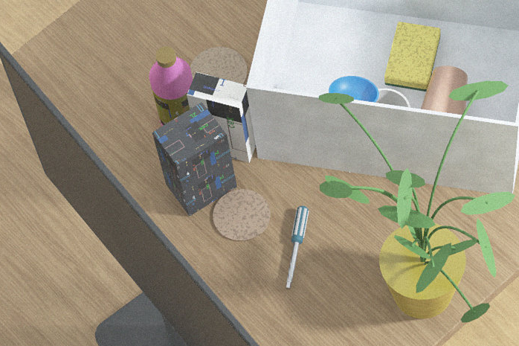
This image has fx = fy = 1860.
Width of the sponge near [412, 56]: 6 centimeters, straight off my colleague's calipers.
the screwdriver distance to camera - 240 centimeters
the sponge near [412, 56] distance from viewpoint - 250 centimeters
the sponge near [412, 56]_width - 6 centimeters
